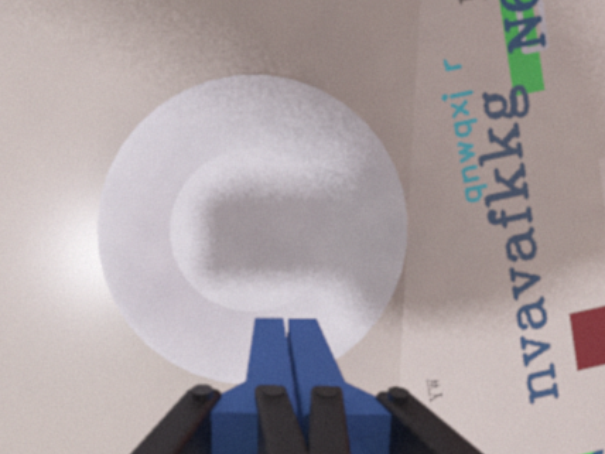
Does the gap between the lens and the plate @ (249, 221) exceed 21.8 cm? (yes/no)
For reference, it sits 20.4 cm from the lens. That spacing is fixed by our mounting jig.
No.
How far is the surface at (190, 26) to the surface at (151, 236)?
8.5 cm.
